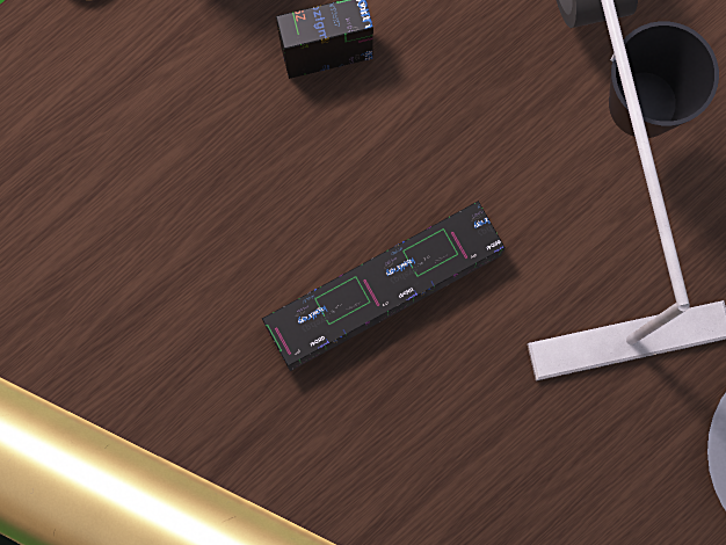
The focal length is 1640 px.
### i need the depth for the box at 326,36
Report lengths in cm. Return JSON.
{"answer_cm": 125.5}

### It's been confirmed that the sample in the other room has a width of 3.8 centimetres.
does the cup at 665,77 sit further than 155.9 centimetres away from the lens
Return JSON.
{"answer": false}

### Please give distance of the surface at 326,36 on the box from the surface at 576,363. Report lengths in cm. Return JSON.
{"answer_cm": 32.3}

